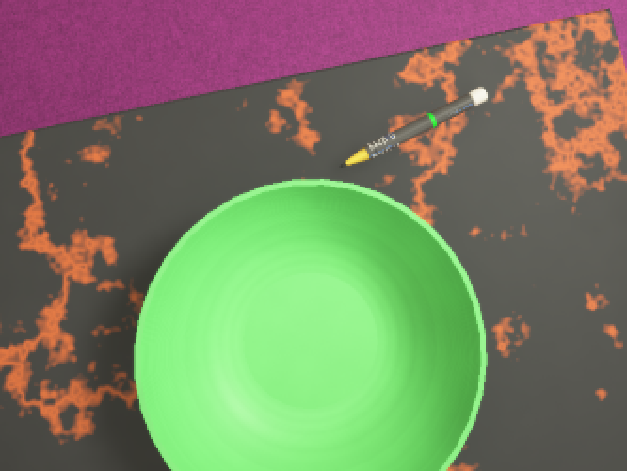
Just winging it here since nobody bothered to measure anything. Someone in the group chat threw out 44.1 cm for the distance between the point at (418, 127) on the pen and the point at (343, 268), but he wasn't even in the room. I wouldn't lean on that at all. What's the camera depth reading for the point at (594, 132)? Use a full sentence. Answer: The distance from the camera to the point at (594, 132) is 36.1 cm.
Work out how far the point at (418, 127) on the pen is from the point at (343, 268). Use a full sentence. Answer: In the real scene, the point at (418, 127) on the pen and the point at (343, 268) are separated by 9.7 cm, point to point.
